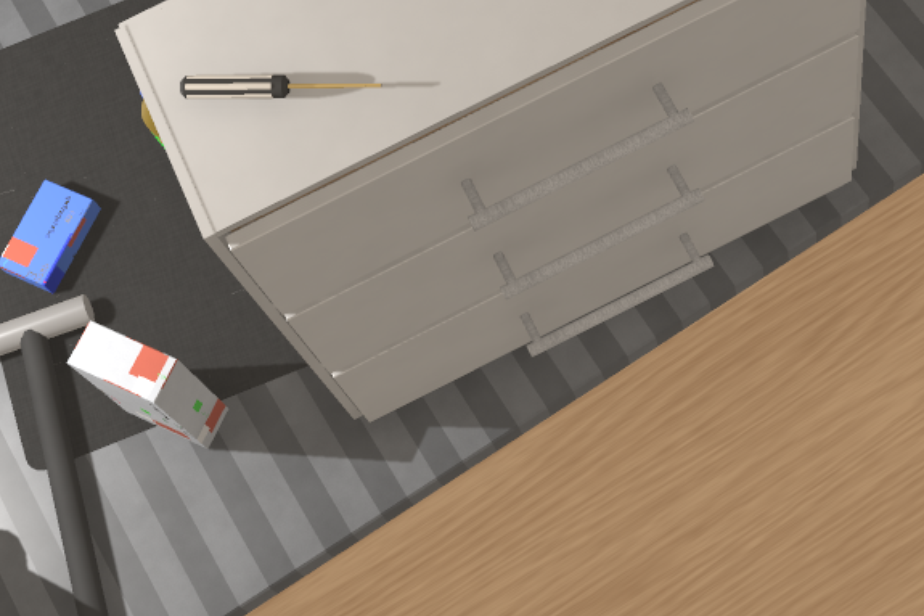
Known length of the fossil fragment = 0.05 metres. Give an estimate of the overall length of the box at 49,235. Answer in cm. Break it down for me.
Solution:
Depth ≈ 177.5 cm
Edges: (24, 280), (73, 191)
Apparent span = √((73 − 24)² + (280 − 191)²) = 102 px
Focal length ≈ 1950 px
Real span = depth × apparent span ÷ focal length = 177.5 × 102 ÷ 1950 = 9.3 cm
